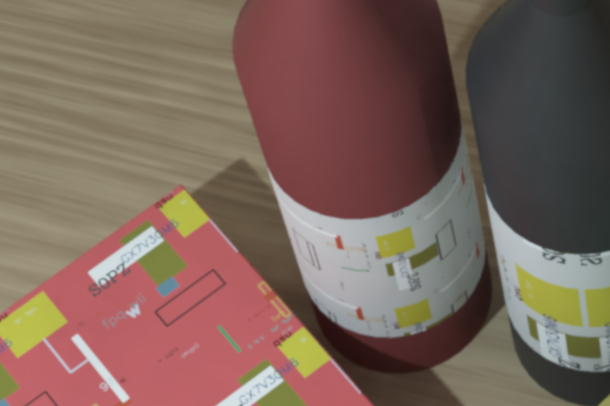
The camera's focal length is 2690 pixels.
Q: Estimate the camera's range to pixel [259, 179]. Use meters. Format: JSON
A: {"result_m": 1.352}
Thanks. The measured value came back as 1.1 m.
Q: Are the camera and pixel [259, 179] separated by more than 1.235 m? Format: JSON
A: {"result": false}
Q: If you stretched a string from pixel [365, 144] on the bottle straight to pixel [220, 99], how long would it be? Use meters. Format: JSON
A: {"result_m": 0.234}
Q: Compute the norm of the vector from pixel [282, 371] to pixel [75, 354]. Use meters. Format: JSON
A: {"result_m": 0.08}
